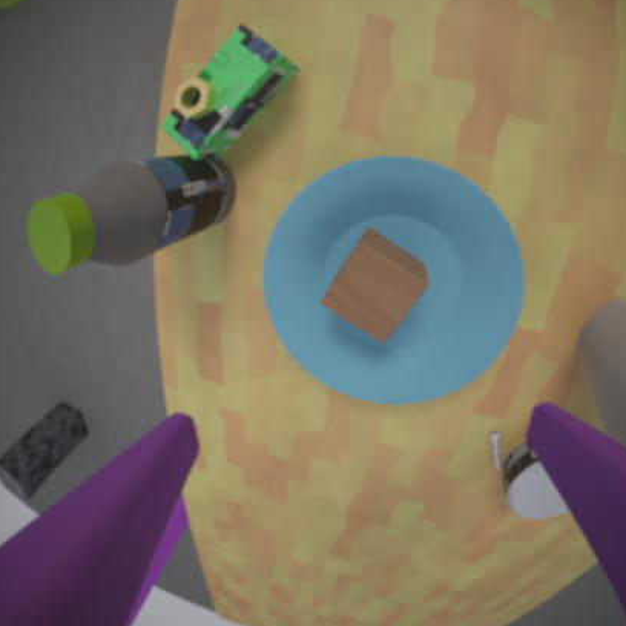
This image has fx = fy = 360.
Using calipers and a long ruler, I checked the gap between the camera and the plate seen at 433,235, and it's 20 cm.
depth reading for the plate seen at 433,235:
20 cm
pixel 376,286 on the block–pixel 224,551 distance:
48 cm
